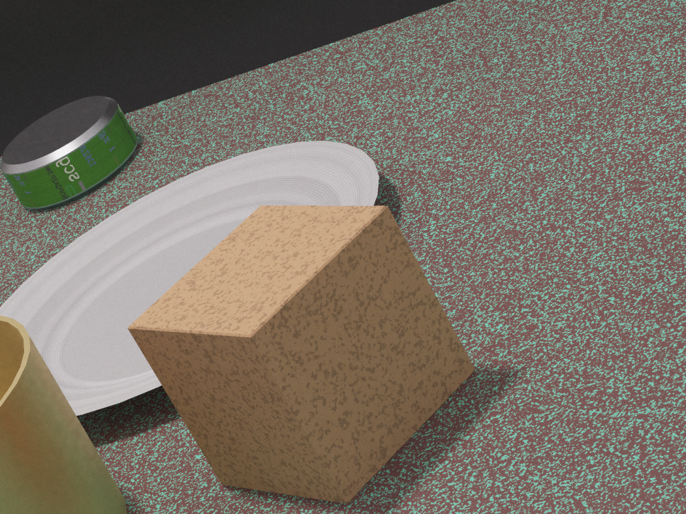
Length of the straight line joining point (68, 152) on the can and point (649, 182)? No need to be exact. 18in
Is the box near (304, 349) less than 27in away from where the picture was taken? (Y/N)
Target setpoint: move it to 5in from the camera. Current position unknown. N
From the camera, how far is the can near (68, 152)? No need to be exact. 58in
